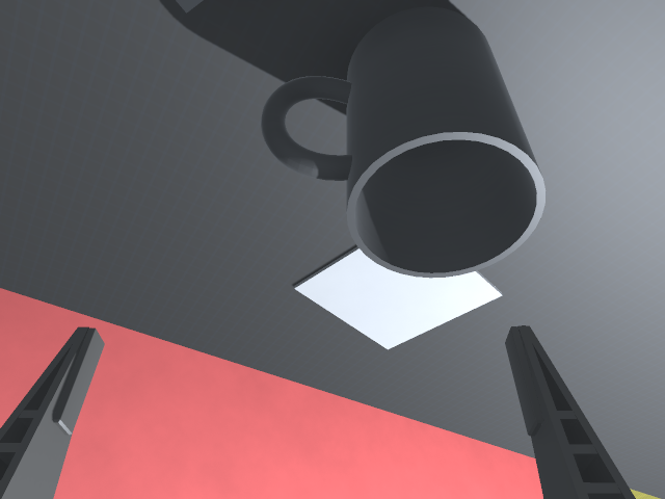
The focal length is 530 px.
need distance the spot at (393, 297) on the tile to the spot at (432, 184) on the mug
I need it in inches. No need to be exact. The spot at (393, 297) on the tile and the spot at (432, 184) on the mug are 6 inches apart.
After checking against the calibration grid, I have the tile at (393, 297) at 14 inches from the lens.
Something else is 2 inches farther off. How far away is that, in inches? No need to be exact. Going by the figure you gave, it's 16 inches.
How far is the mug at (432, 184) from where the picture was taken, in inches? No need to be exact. The camera sees the mug at (432, 184) at a depth of 9 inches.
